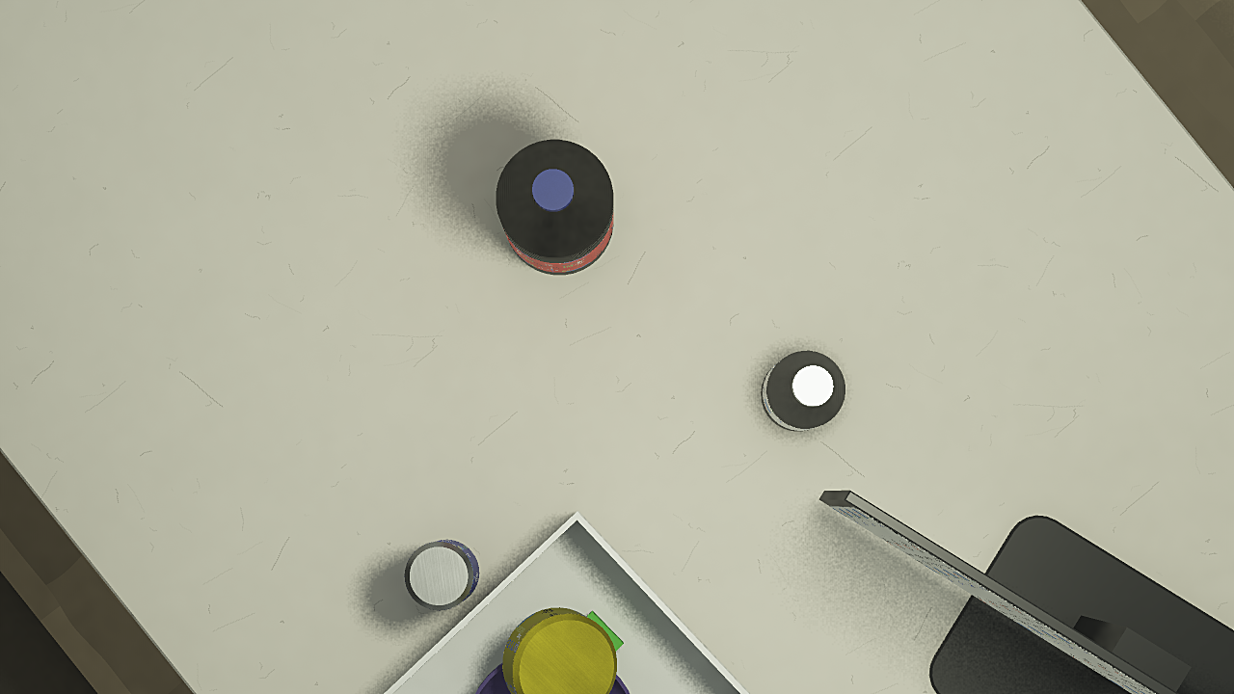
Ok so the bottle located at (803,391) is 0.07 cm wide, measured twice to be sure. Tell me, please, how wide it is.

That 0.07 cm doesn't fit this picture. I'd estimate 0.07 metres.

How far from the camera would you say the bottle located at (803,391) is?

~2.78 metres

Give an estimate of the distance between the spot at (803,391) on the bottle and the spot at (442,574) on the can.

~0.32 metres

